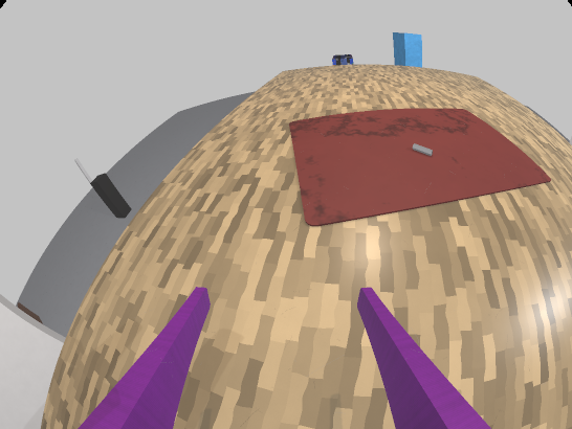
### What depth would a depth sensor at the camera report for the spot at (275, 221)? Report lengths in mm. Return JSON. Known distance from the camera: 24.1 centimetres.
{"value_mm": 241}

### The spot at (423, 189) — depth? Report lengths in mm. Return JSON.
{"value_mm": 226}

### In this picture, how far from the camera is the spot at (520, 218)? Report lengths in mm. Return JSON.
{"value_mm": 163}

